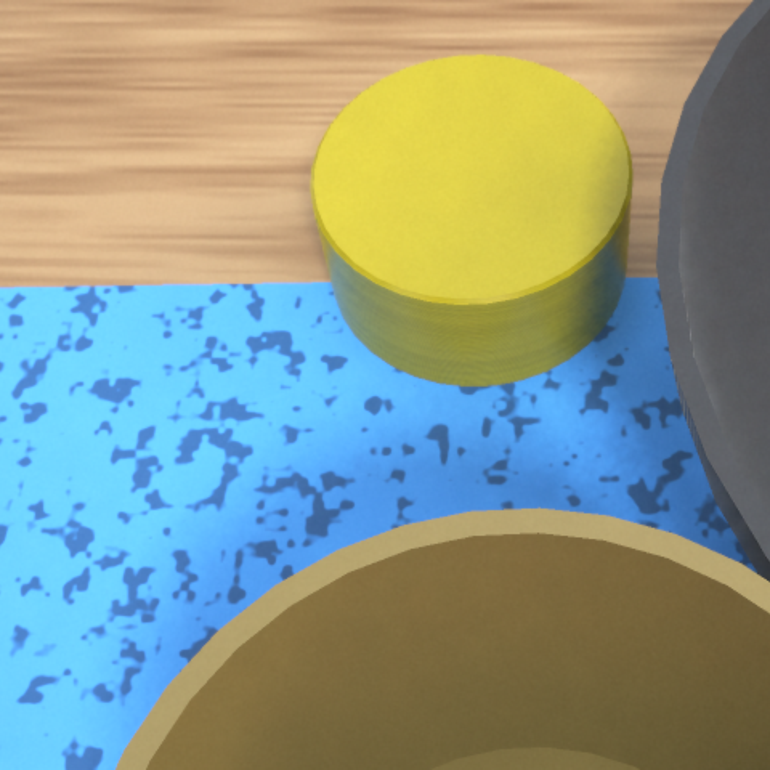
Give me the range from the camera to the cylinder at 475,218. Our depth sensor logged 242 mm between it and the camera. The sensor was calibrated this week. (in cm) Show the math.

Distance = 24.2 cm (as stated)
So the depth is 24.2 cm.
